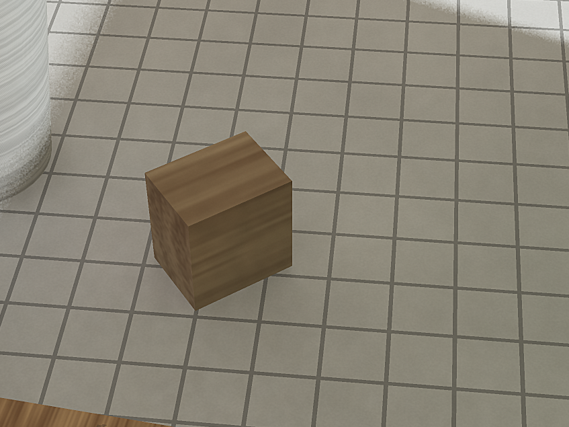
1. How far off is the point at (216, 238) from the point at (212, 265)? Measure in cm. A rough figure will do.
1 cm.
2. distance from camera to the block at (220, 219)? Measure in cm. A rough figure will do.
36 cm.
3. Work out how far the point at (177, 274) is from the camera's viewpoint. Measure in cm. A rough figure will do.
38 cm.
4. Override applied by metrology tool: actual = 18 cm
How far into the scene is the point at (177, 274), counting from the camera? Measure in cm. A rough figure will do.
18 cm.
